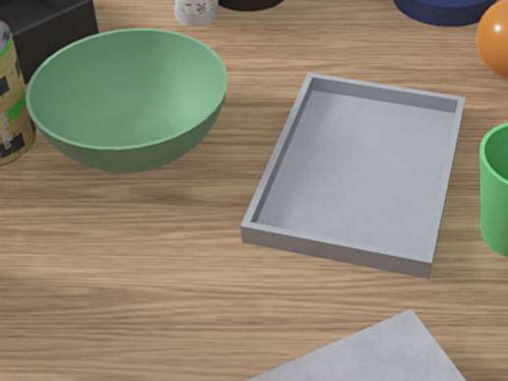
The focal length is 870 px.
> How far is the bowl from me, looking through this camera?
Its depth is about 78.4 centimeters.
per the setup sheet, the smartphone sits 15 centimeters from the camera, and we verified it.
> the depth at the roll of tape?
About 87.5 centimeters from the camera.
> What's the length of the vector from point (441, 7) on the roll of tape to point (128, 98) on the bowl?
32.4 centimeters or so.
